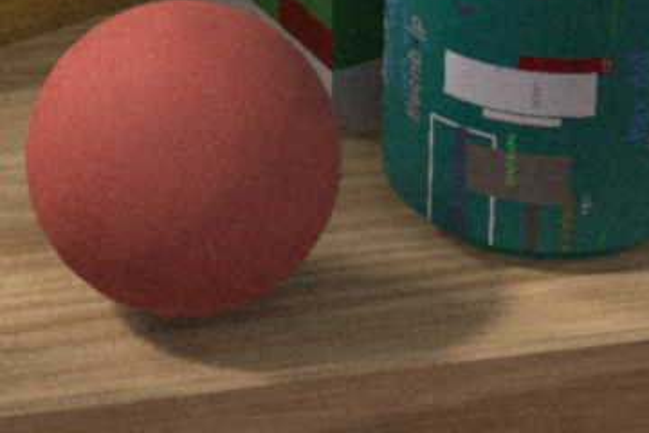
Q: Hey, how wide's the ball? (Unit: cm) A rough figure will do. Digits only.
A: 7
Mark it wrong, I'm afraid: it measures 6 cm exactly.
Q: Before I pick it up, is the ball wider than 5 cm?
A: yes
